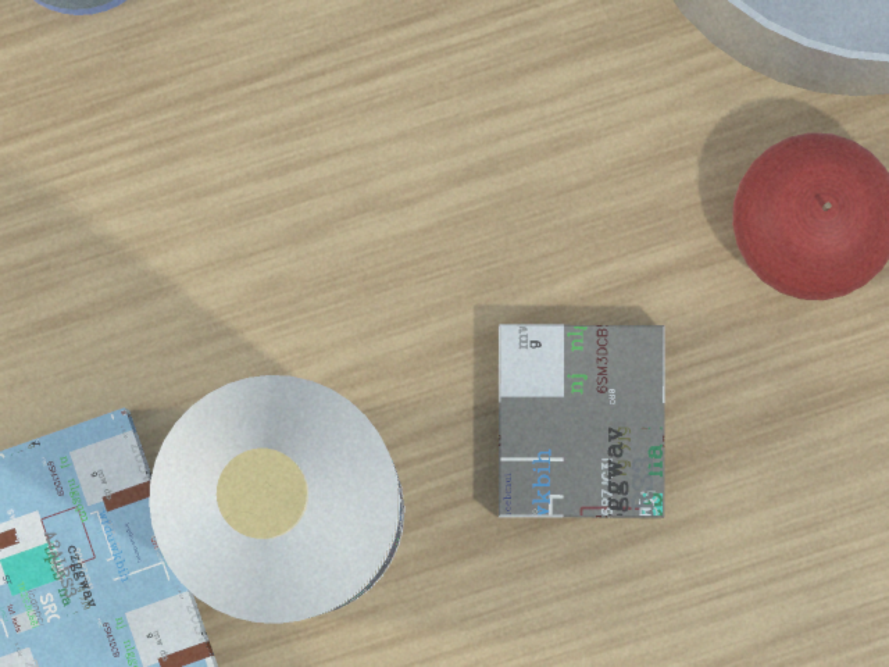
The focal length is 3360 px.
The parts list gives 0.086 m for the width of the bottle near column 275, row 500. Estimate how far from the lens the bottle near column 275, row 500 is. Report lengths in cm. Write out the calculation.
Actual span = 8.6 cm, as given
Opposite edges: (164, 555), (383, 445)
Span in pixels = √((383 - 164)² + (555 - 445)²) = 245 px
Depth = focal length × actual span / span in pixels = 3360 × 8.6 / 245 = 117.9 cm
